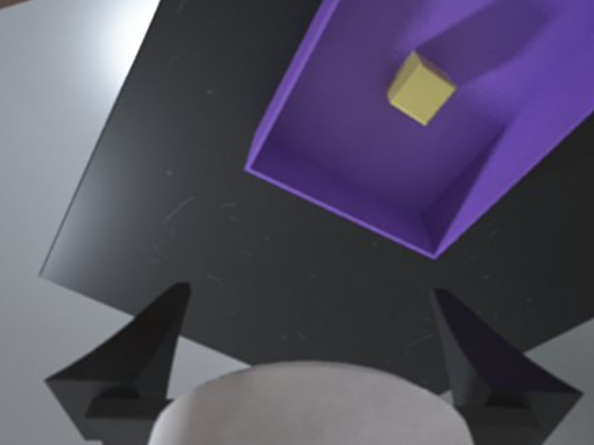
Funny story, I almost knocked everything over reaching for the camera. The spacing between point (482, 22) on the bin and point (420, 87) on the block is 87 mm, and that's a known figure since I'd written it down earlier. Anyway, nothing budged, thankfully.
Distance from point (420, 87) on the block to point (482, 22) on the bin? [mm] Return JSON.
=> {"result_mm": 87}
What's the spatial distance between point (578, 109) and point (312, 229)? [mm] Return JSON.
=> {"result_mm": 319}
